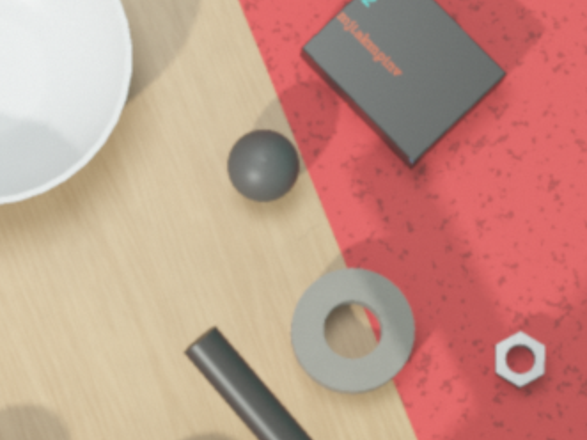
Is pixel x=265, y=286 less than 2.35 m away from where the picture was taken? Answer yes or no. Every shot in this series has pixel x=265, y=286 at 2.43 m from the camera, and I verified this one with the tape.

no

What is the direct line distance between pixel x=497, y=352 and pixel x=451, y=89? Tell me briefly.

I get 0.16 m.

